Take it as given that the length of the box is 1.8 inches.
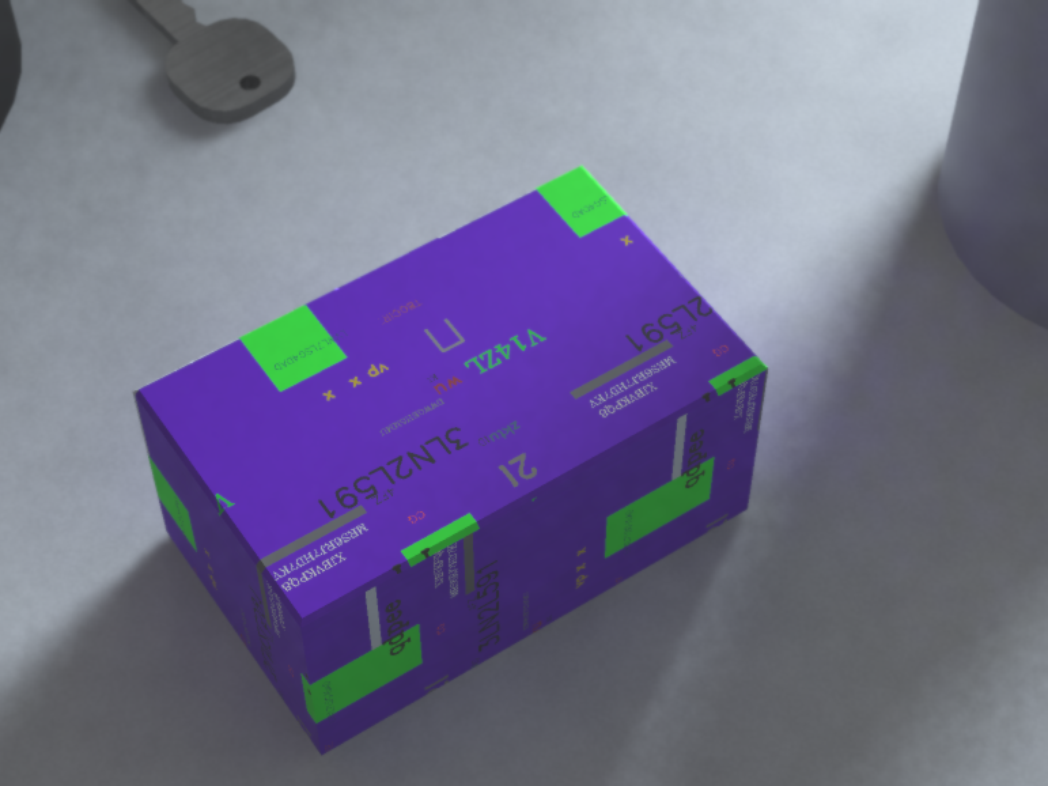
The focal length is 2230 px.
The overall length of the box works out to 1.8 inches.
